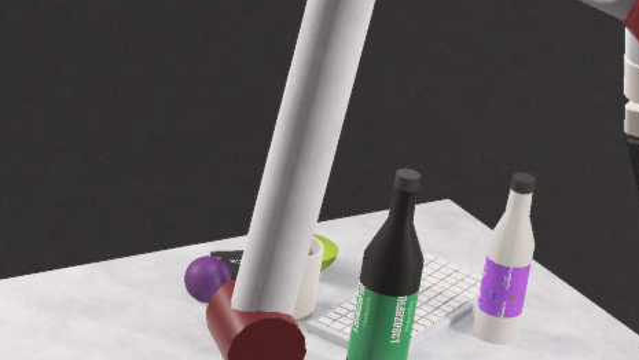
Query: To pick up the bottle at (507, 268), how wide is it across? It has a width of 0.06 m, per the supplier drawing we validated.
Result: 0.06 m.
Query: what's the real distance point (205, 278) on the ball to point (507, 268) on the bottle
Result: 0.4 m.
